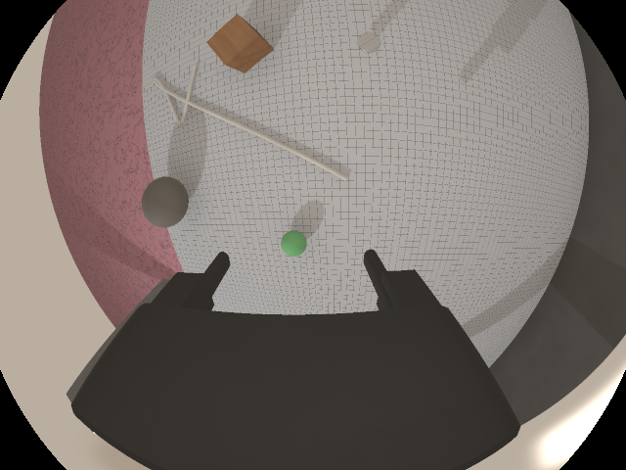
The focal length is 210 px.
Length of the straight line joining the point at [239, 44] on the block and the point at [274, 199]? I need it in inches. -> 6.5 in
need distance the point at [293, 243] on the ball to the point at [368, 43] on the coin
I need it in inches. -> 8.5 in
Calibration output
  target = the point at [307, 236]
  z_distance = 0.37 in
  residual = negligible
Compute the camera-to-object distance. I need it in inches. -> 0.37 in can't be right. It looks like about 9.6 in.
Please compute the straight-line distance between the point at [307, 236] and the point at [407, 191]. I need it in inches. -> 4.8 in
